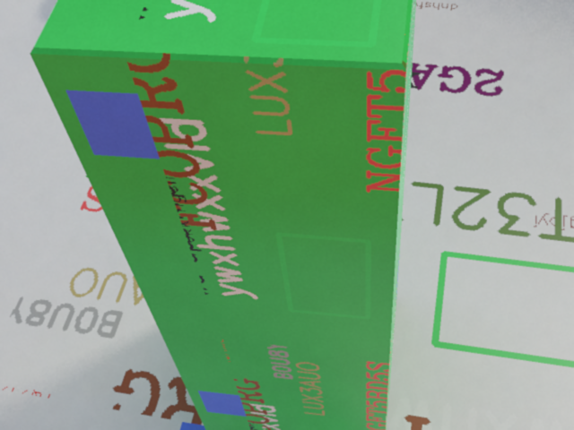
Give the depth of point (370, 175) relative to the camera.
About 151 mm
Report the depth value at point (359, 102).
About 135 mm
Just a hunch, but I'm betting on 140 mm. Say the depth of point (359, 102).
About 135 mm
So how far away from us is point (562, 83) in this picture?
About 394 mm
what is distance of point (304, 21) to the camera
About 135 mm
